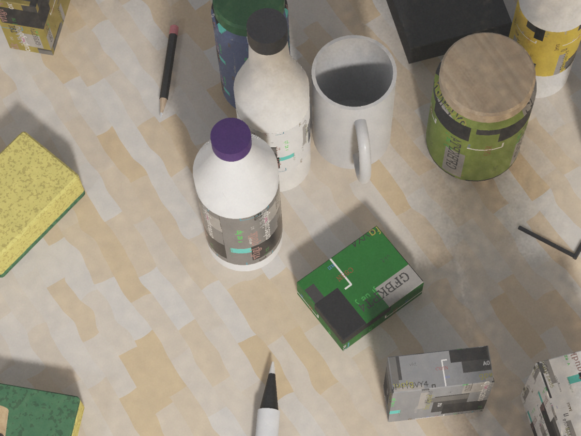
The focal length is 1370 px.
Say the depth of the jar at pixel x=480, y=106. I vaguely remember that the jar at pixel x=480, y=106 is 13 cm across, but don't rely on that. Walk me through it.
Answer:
Real size ≈ 8.1 cm
Edge pixels: (431, 97), (529, 116)
Size in the image = √((529 - 431)² + (116 - 97)²) = 100 px
Distance from the camera = focal length × real size / size in the image = 1370 × 8.1 / 100 = 111.0 cm
